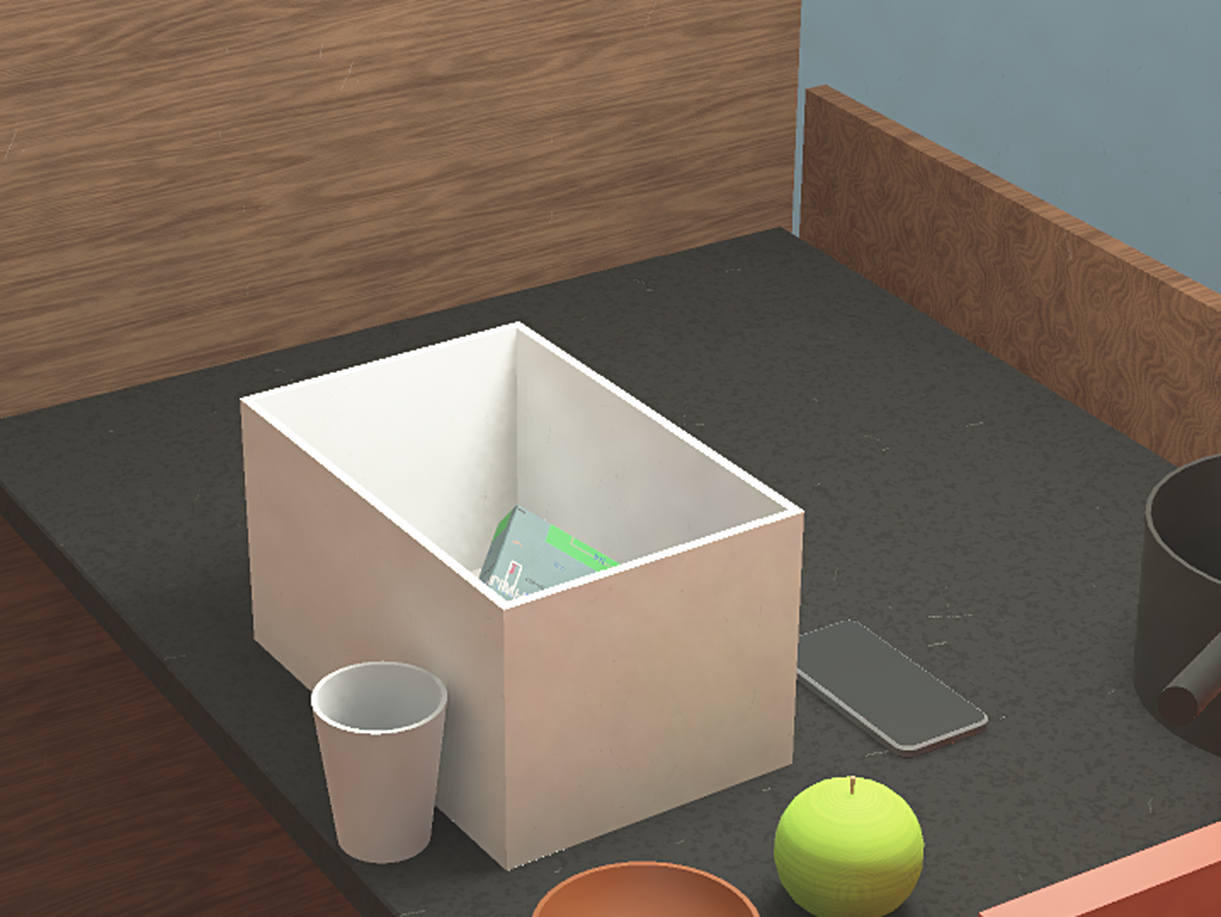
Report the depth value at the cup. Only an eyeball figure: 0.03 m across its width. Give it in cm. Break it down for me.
True size: about 6.3 cm
Edge pixels: (323, 762), (437, 762)
Apparent size = 437 - 323 = 114 px
Focal length: about 3020 px
Distance from the camera = focal length * true size / apparent size = 3020 * 6.3 / 114 = 166.9 cm
